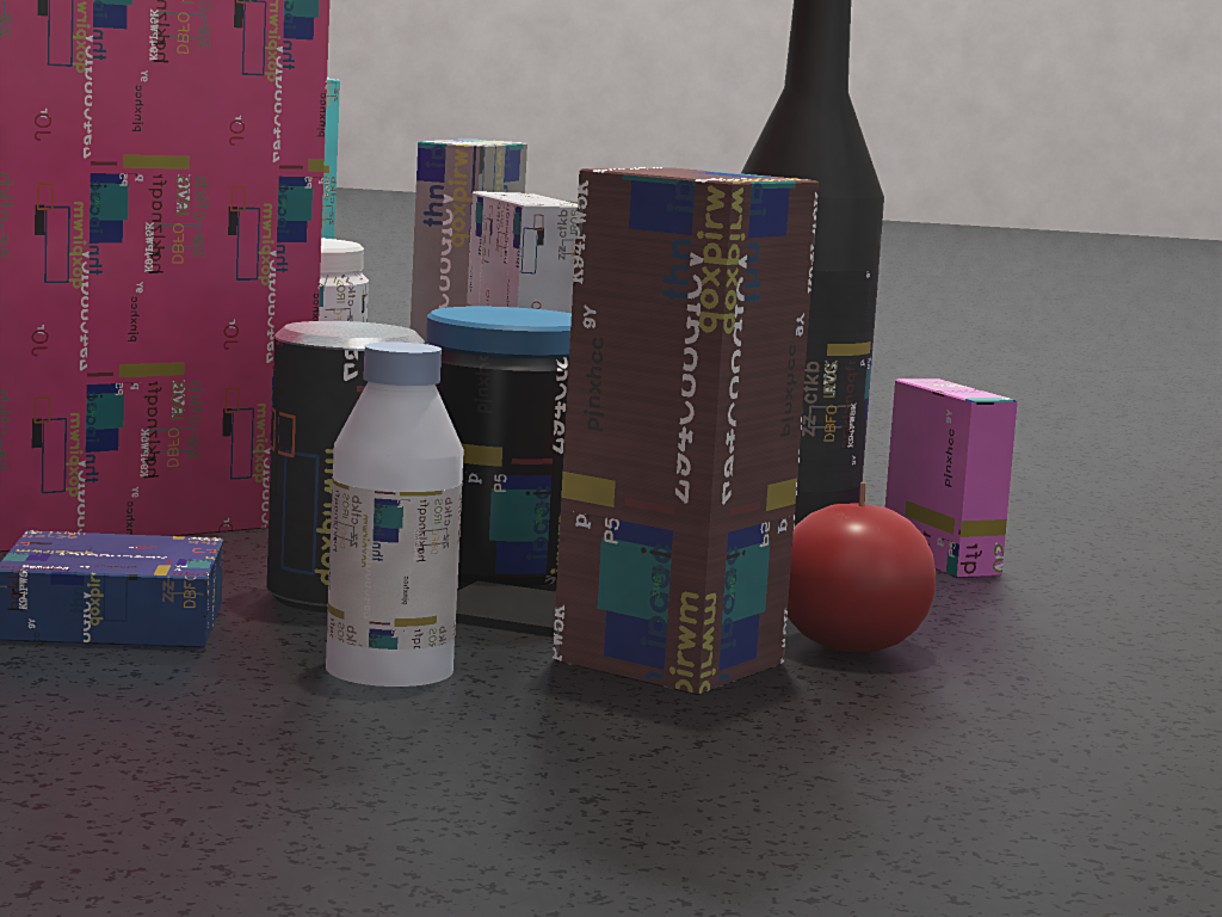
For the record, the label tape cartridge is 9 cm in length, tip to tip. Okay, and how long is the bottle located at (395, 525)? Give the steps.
Distance ≈ 88.2 cm
Edge pixels: (389, 686), (402, 342)
Apparent size = √((402 - 389)² + (686 - 342)²) = 344 px
Focal length ≈ 2260 px
Real size = distance × apparent size / focal length = 88.2 × 344 / 2260 = 13.4 cm
